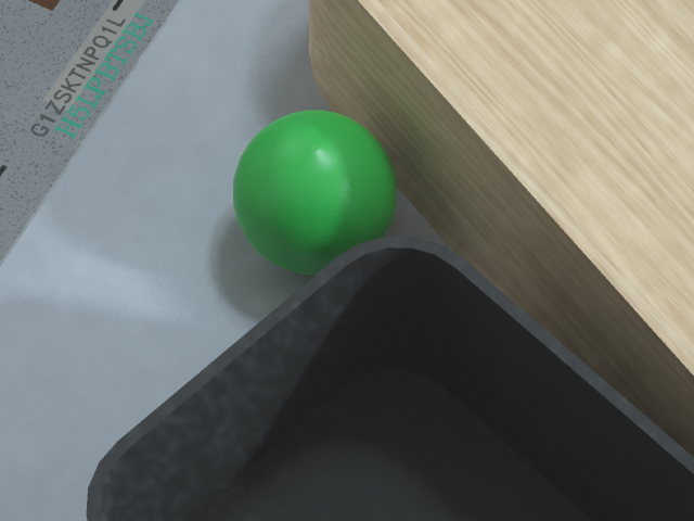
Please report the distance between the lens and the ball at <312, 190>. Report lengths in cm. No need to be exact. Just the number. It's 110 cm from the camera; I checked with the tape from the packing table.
110
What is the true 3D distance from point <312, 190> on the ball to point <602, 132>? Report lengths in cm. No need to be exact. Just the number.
17
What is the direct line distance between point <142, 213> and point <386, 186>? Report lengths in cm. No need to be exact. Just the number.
13
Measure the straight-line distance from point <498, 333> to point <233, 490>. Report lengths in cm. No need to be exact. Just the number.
15
